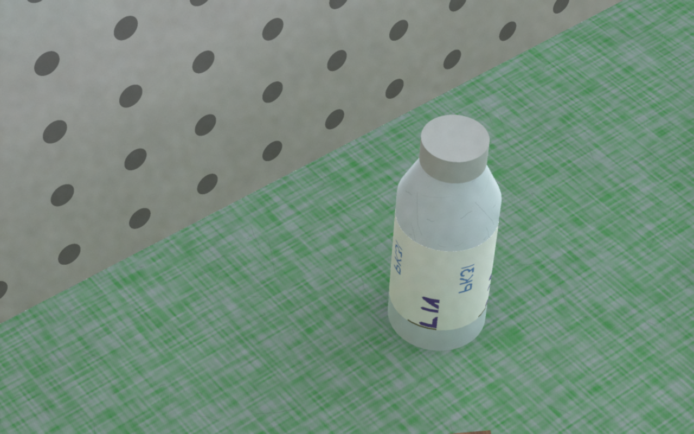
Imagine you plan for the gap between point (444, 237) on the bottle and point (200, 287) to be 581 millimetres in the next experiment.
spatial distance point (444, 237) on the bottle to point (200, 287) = 141 millimetres
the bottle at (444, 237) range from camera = 779 millimetres
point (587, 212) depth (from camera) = 902 millimetres
